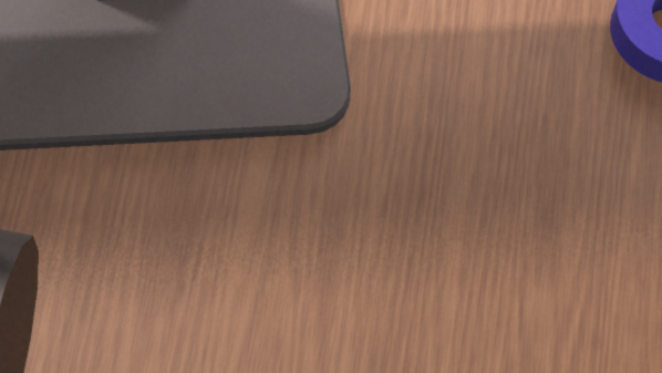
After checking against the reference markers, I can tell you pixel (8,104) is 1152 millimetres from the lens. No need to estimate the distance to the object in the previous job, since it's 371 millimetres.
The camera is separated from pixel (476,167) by 1174 millimetres.
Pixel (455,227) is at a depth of 1152 millimetres.
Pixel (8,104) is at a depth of 1152 millimetres.
